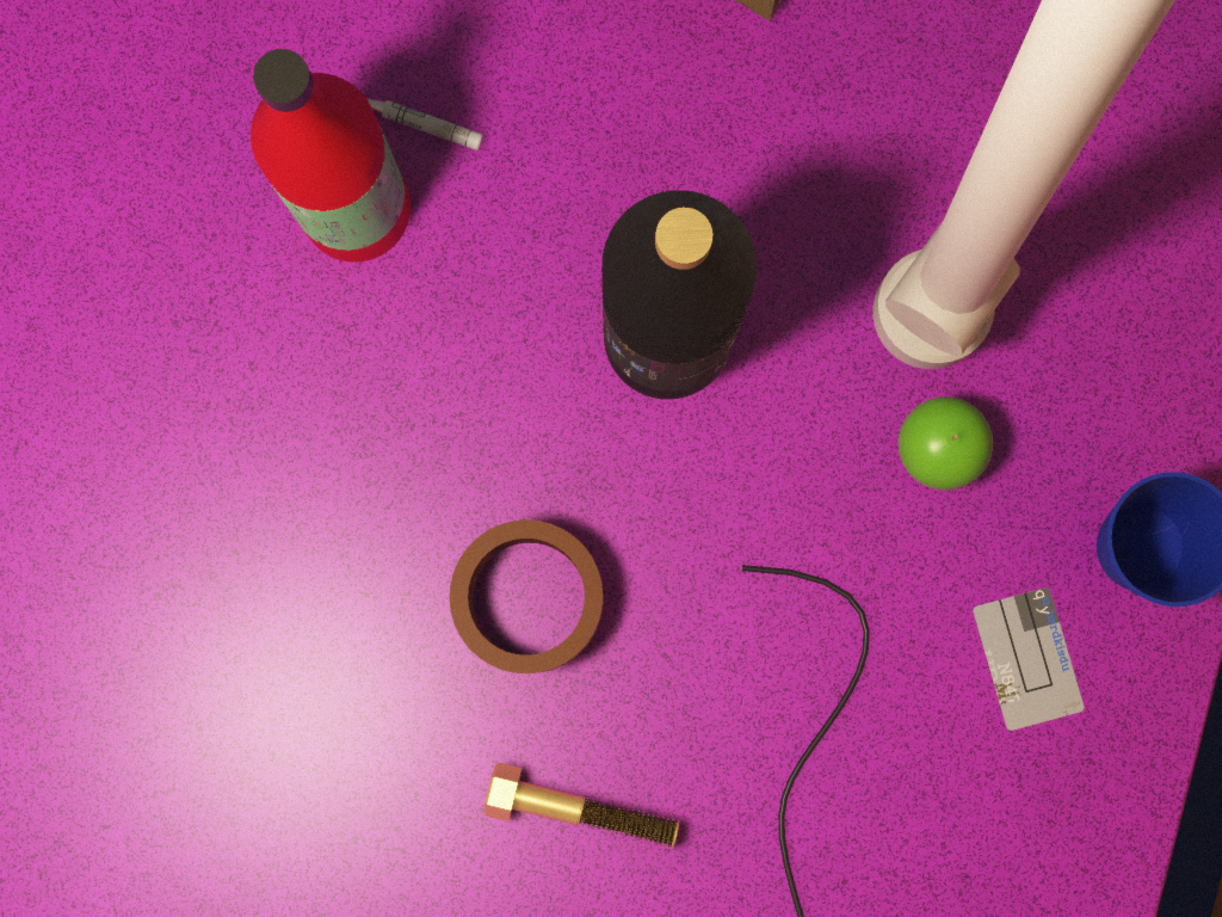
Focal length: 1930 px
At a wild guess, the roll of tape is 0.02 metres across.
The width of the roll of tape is 0.1 metres.
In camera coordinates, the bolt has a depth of 1.27 metres.
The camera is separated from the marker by 1.33 metres.
